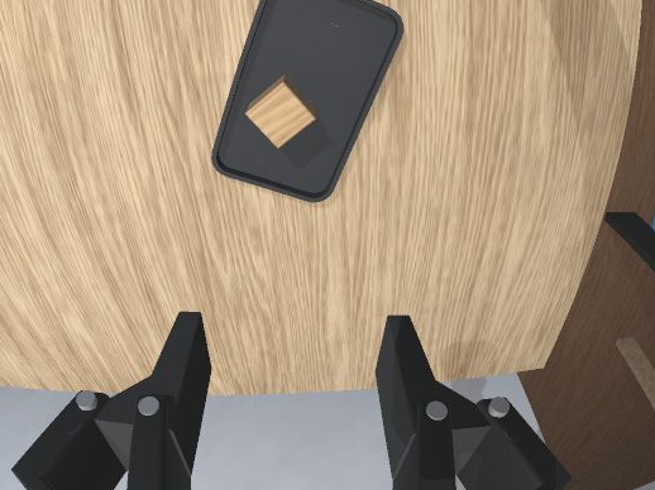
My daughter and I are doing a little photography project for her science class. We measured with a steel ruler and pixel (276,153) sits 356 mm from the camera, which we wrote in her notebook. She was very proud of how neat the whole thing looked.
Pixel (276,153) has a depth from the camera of 356 mm.
